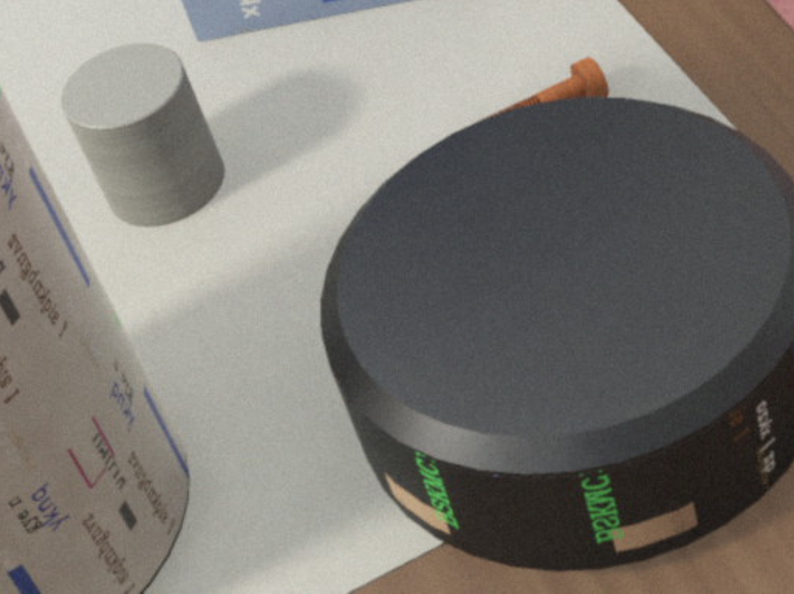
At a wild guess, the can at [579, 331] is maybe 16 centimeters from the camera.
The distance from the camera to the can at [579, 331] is 30 centimeters.
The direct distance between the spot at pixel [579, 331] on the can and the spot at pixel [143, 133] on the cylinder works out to 11 centimeters.
